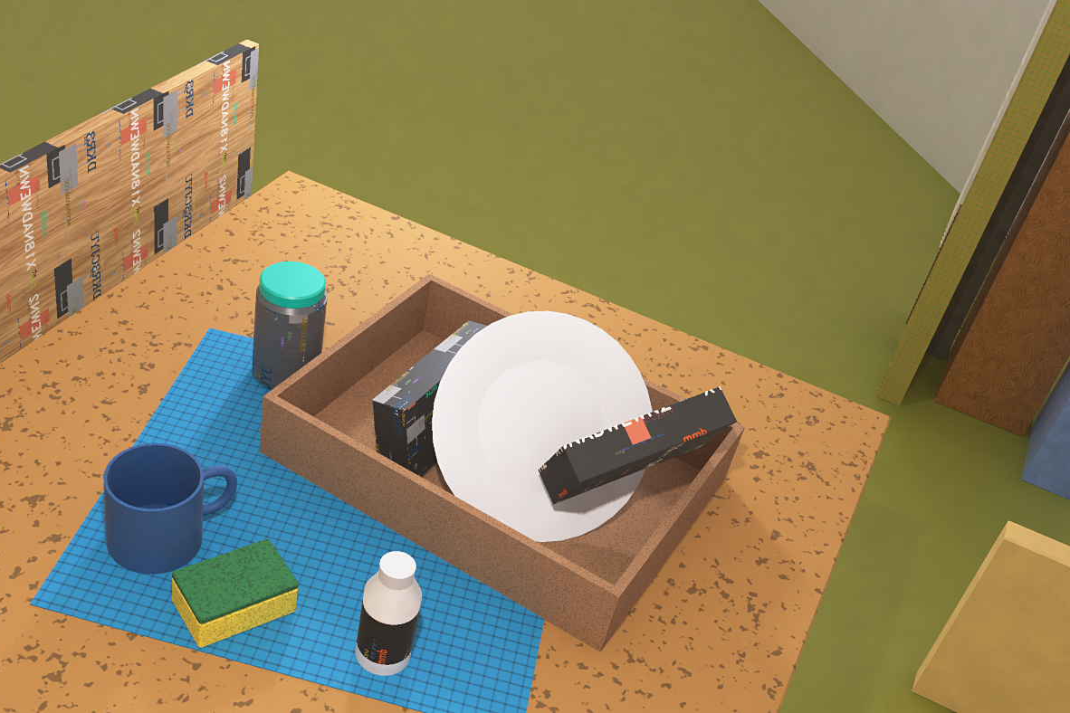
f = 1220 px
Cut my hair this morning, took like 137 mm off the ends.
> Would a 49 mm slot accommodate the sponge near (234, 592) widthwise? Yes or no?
No
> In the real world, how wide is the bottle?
Approx. 48 mm
